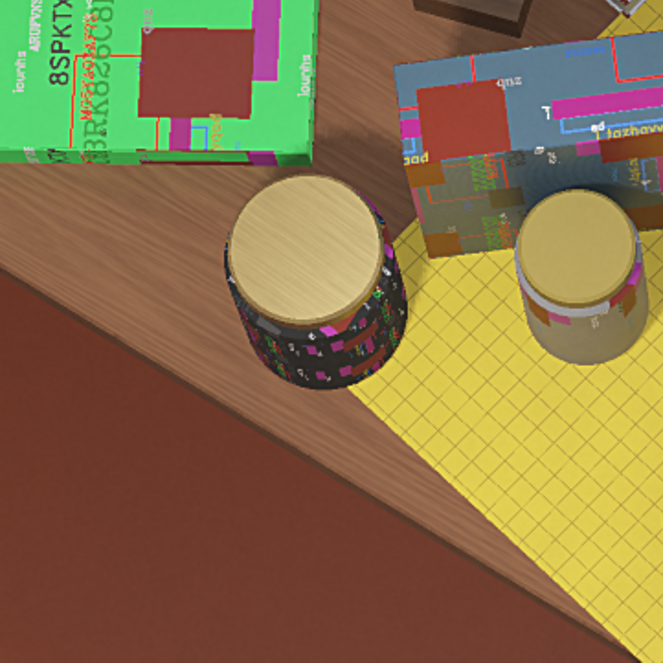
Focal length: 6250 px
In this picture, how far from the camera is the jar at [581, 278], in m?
~3.25 m.
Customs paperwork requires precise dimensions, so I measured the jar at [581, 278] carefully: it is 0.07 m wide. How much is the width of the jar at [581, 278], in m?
0.07 m.
